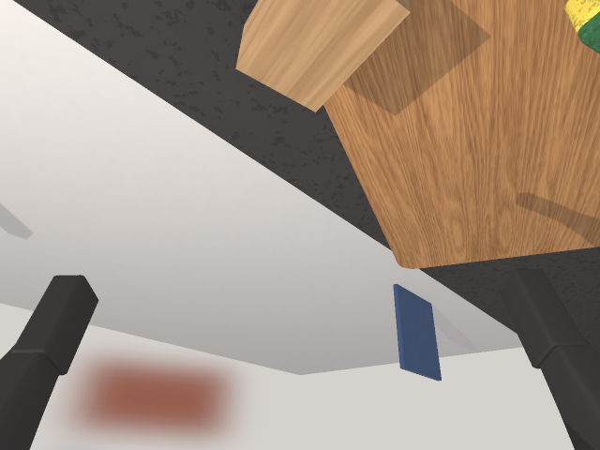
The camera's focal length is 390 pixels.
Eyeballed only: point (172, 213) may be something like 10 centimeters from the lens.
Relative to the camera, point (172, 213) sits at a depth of 213 centimeters.
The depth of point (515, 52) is 19 centimeters.
